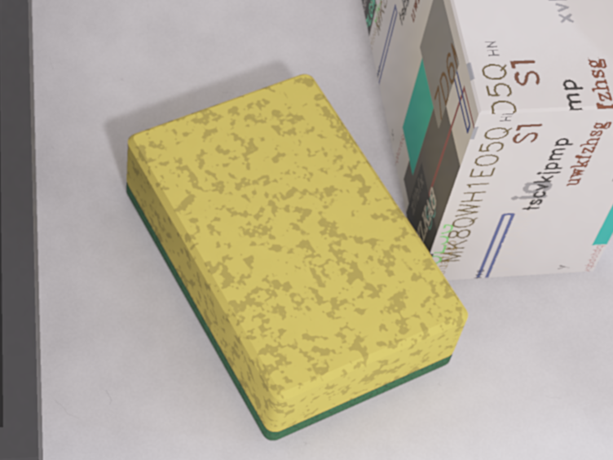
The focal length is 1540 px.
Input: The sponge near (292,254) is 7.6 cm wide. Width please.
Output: 7.6 cm
